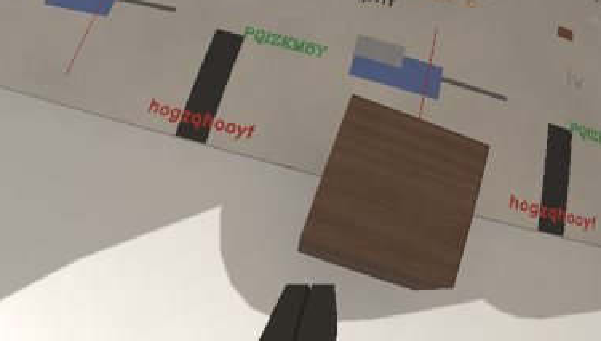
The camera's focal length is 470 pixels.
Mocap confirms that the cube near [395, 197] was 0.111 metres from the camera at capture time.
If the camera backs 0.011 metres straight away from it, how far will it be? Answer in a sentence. That would be 0.122 metres.
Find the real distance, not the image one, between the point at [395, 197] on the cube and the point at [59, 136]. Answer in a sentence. Taking depth into account, the point at [395, 197] on the cube and the point at [59, 136] are 0.121 metres apart.
